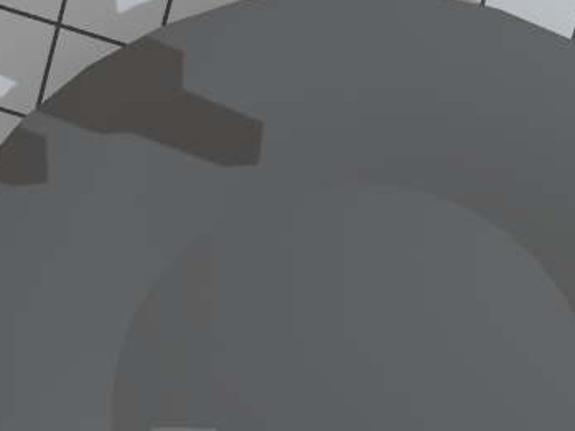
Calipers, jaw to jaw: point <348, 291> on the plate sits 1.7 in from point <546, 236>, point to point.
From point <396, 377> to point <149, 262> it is 2.3 in.
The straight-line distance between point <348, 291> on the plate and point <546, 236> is 1.7 in.
